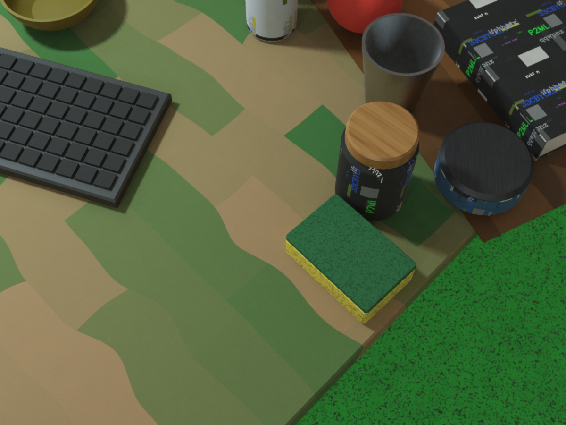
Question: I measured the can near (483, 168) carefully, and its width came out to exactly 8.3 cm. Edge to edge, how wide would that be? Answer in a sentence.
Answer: Width-wise, the can near (483, 168) comes in at 8.3 cm.

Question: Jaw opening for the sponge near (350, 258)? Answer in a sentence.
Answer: The width across the sponge near (350, 258) works out to 6.8 cm.

